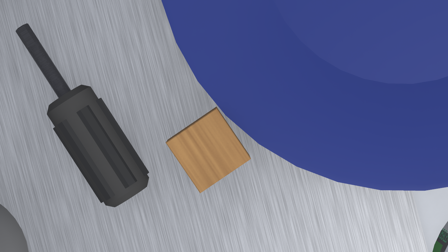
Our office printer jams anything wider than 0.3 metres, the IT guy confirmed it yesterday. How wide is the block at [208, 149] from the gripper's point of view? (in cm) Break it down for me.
Depth ≈ 55.0 cm
Edge pixels: (182, 167), (234, 132)
Apparent size = sqrt((234 - 182)^2 + (167 - 132)^2) = 63 px
Focal length ≈ 1210 px
True size = depth * apparent size / focal length = 55.0 * 63 / 1210 = 2.9 cm
